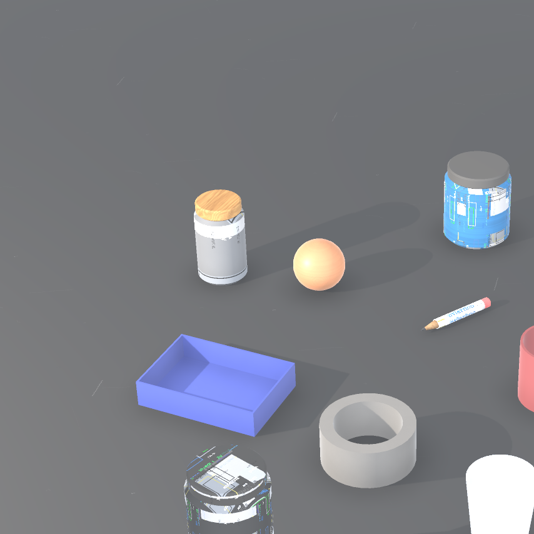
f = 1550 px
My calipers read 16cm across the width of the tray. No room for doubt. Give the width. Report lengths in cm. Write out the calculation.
Actual span ≈ 16.0 cm (given)
Answer: 16.0 cm
